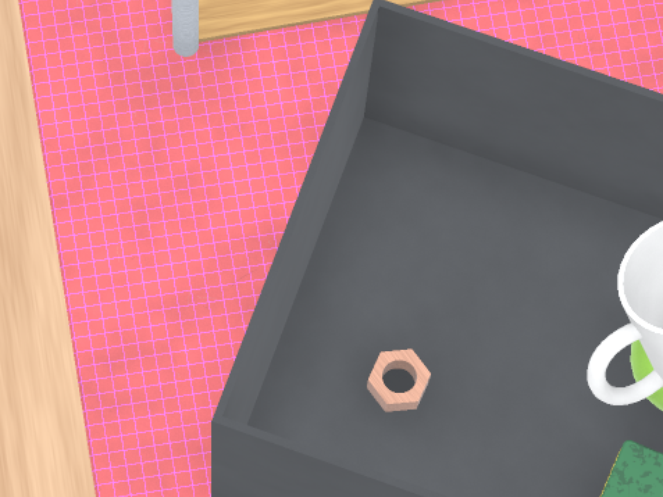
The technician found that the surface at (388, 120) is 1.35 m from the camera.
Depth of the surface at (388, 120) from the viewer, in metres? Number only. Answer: 1.35
